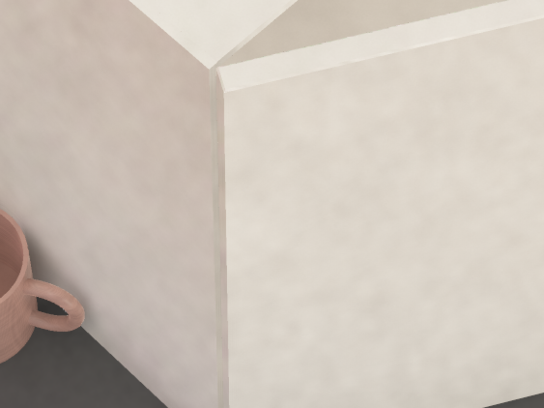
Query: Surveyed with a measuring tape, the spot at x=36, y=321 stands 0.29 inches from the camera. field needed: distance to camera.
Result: That 0.29 inches doesn't fit this picture. I'd estimate 61.6 inches.
